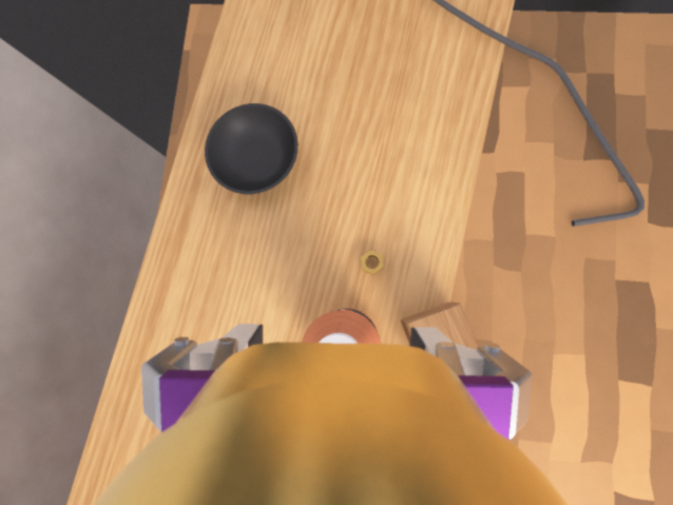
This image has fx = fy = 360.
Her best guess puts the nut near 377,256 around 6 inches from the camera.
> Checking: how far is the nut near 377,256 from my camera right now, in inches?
12.6 inches
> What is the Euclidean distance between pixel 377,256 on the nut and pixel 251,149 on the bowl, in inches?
6.4 inches
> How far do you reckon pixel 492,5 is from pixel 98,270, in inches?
30.1 inches
